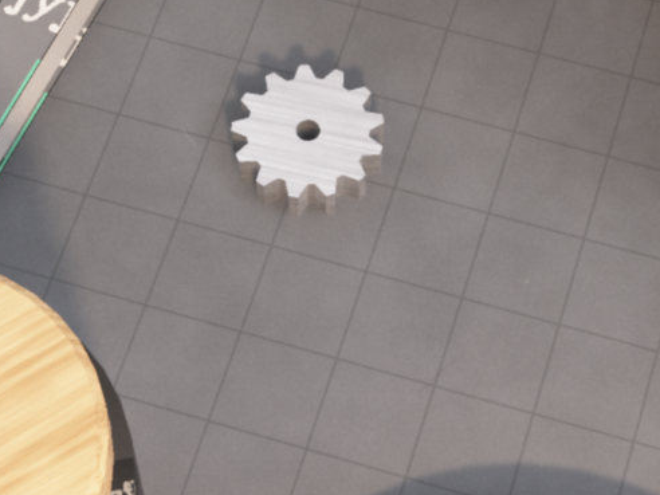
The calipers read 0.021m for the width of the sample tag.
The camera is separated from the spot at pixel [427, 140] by 0.61m.
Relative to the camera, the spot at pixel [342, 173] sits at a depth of 0.6m.
